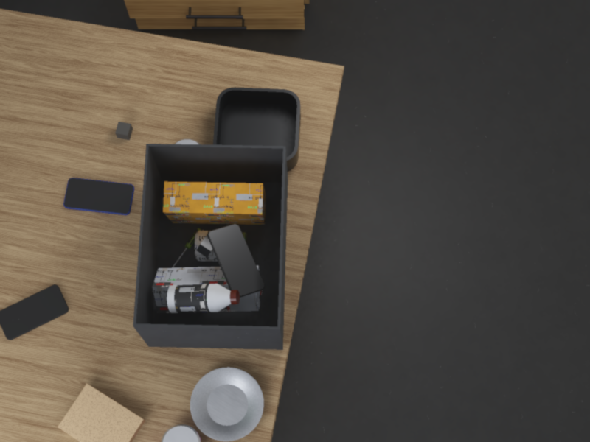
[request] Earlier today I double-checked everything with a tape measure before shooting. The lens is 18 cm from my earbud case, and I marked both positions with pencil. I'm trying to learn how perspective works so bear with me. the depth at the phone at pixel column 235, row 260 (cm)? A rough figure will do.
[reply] 226
